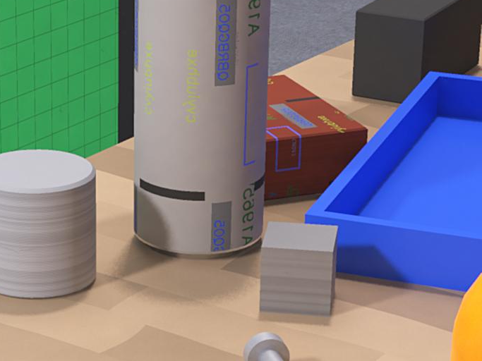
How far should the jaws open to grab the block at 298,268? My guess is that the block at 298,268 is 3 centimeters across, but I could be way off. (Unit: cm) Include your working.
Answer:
Distance ≈ 69.8 cm
Endpoints: (260, 266), (335, 271)
Span in the image = sqrt((335 - 260)^2 + (271 - 266)^2) = 75 px
Focal length ≈ 1880 px
Real span = distance * span in the image / focal length = 69.8 * 75 / 1880 = 2.8 cm
